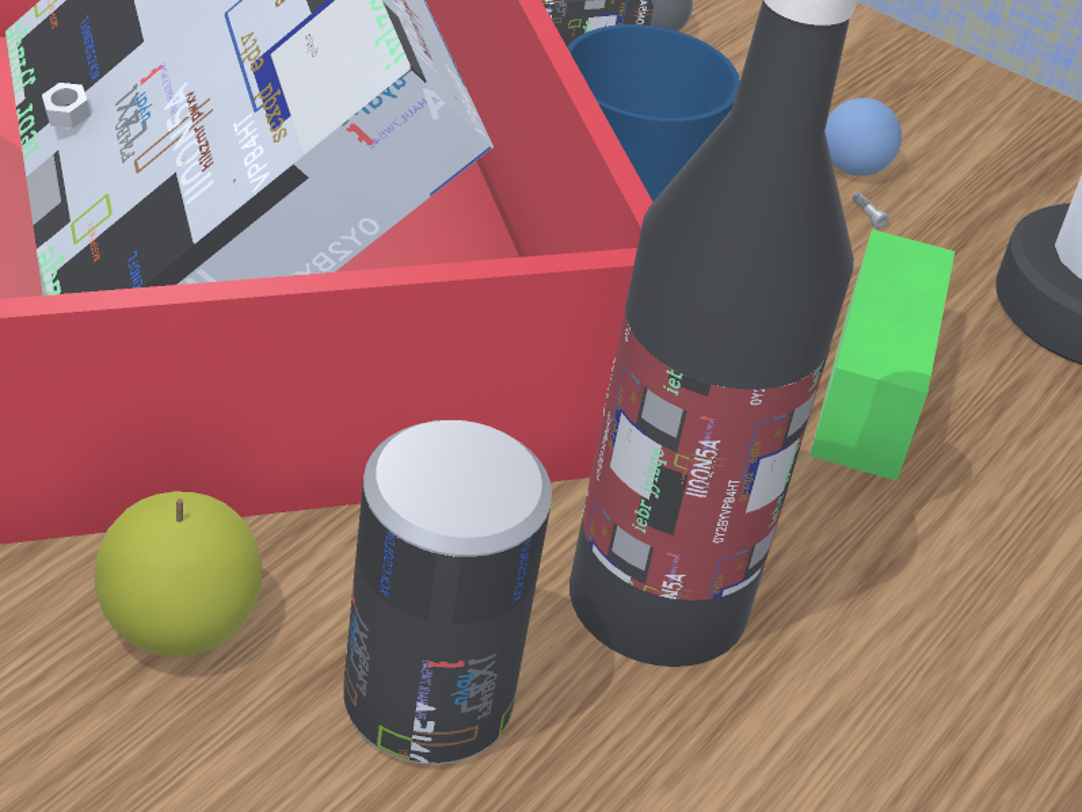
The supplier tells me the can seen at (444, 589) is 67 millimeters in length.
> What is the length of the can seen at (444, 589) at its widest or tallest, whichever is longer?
67 millimeters
